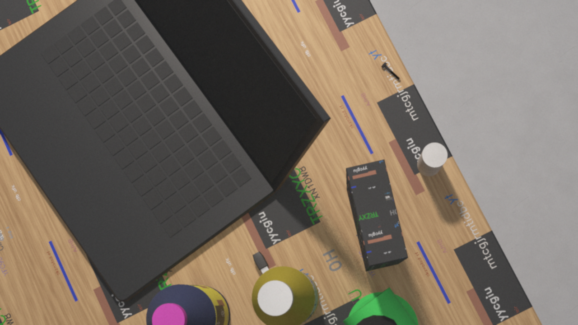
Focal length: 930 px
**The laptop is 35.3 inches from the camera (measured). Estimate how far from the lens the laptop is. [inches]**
35.3 inches

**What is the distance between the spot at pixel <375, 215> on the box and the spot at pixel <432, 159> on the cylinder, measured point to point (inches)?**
Around 4.8 inches

